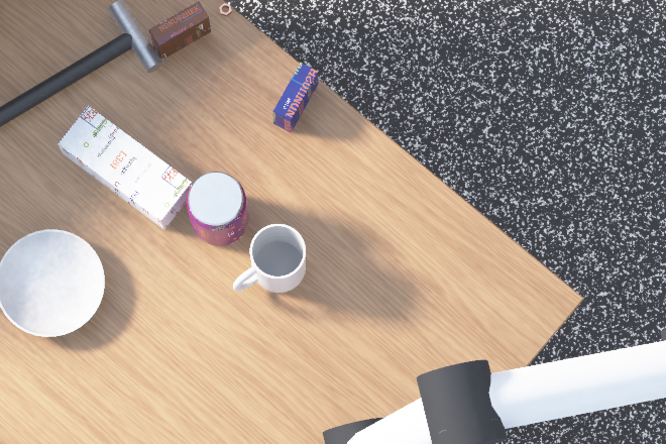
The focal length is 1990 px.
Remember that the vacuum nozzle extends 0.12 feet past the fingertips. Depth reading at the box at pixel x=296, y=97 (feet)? 9.1 feet.
